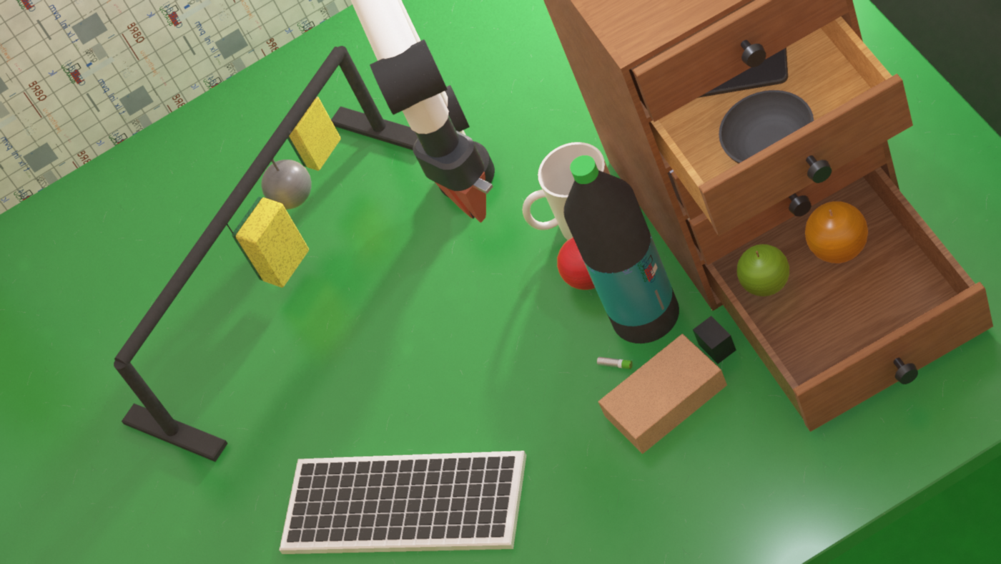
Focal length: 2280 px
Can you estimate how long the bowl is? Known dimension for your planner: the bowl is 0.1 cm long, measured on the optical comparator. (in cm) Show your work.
0.1 cm can't be right, so I'll go by the picture.
Depth ≈ 259.9 cm
Endpoints: (720, 142), (799, 97)
Size in the image = √((799 − 720)² + (142 − 97)²) = 91 px
Physical size = depth × size in the image ÷ focal length = 259.9 × 91 ÷ 2280 = 10.4 cm
